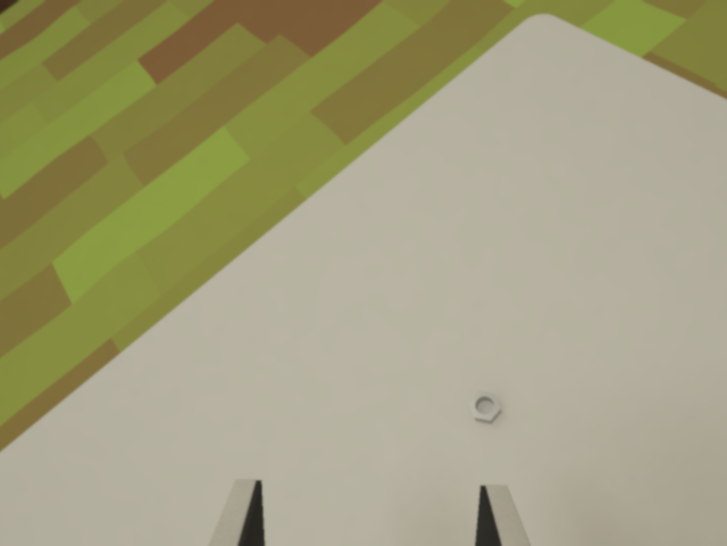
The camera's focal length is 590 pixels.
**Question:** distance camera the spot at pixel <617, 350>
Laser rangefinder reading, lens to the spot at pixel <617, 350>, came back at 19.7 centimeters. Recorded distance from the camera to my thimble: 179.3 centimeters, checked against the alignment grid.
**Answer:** 19.7 centimeters

